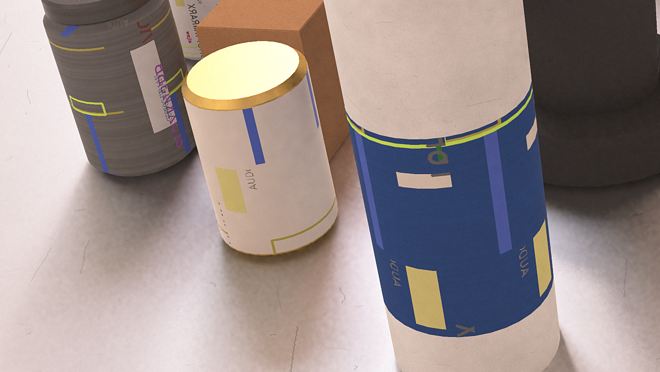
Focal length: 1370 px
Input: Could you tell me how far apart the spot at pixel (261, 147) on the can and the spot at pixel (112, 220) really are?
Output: I'd say 0.16 m.
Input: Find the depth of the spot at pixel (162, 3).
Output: Close to 0.88 m.
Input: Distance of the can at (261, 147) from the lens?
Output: About 0.77 m.
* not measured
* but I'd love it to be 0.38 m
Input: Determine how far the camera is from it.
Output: About 0.77 m.
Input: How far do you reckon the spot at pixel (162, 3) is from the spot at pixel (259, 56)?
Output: It comes to 0.12 m.
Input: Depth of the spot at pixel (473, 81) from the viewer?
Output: Estimated at 0.59 m.
